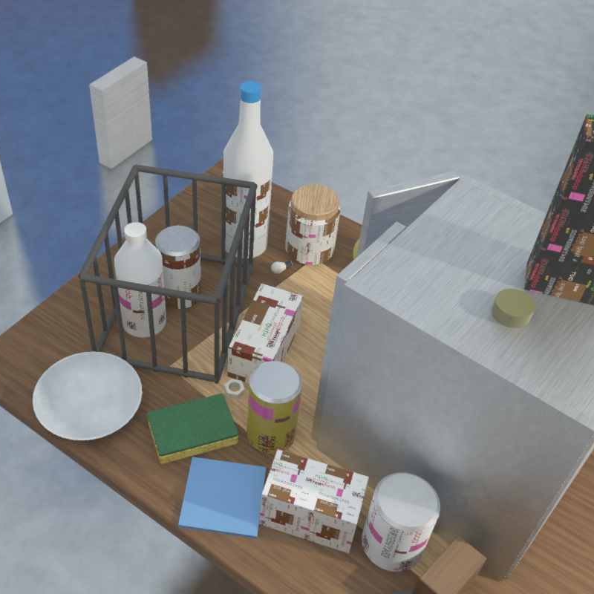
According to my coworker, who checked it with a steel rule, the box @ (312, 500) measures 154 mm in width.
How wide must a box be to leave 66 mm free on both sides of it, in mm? That would be 286 mm.
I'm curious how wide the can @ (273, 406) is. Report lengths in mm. 86 mm wide.
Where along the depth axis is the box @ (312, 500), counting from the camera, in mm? The camera is 1274 mm from the box @ (312, 500).
